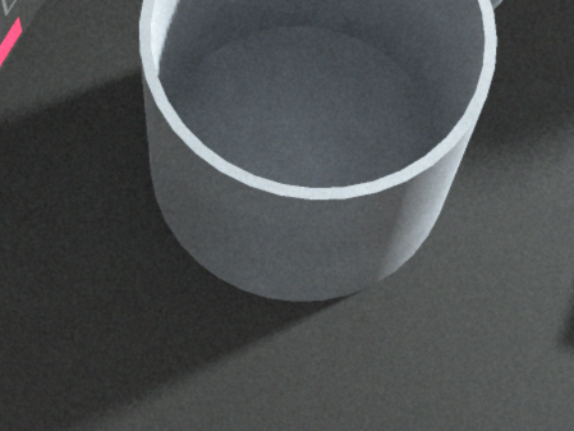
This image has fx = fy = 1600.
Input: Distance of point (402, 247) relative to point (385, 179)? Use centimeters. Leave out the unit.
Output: 6.6
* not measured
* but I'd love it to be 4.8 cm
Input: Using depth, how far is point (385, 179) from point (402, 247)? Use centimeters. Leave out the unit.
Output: 6.6
